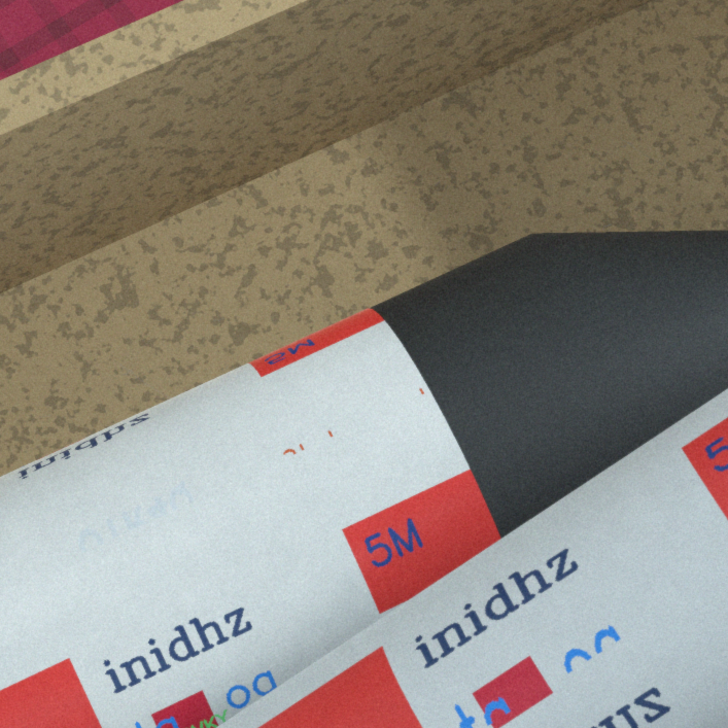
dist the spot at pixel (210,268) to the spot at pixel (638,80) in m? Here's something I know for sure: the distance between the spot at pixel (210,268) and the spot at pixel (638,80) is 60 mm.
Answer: 0.06
